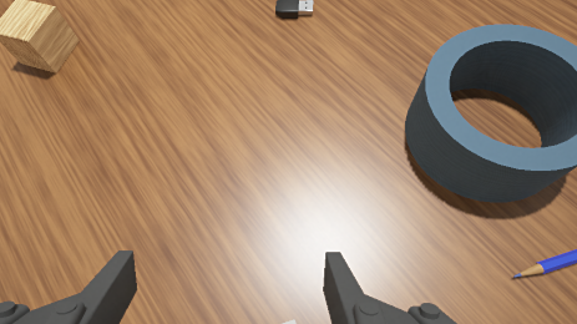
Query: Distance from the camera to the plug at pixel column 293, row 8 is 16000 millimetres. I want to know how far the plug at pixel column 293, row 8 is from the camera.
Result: Roughly 322 millimetres. The 16000 millimetres figure must have the wrong number or unit.
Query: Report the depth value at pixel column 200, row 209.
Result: roughly 253 millimetres
